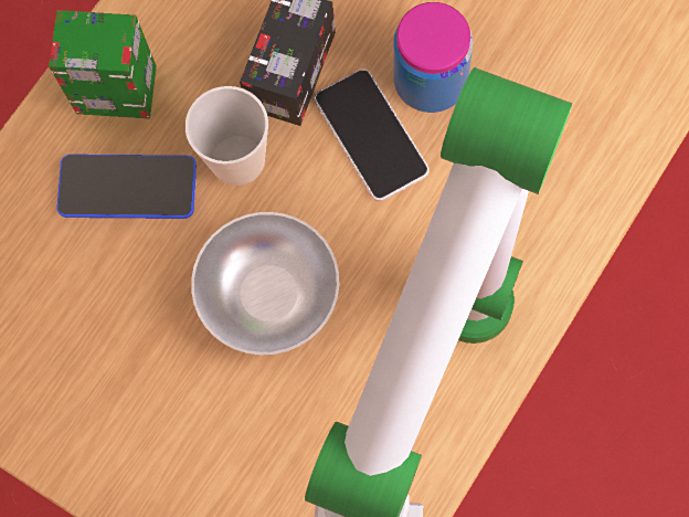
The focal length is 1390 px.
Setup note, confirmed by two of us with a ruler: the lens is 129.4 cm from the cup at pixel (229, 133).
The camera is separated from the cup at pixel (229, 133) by 129.4 cm.
